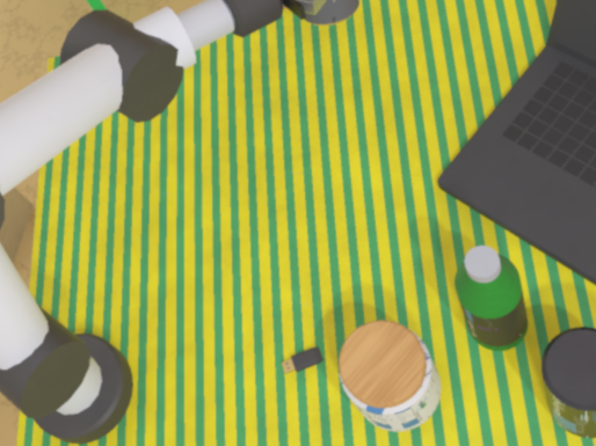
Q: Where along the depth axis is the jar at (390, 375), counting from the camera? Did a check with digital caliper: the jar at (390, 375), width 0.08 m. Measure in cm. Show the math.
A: True span = 8.0 cm, as given
Endpoints: (350, 395), (429, 356)
Apparent span = sqrt((429 - 350)**2 + (395 - 356)**2) = 88 px
Focal length ~ 1010 px
Depth = focal length * true span / apparent span = 1010 * 8.0 / 88 = 91.8 cm
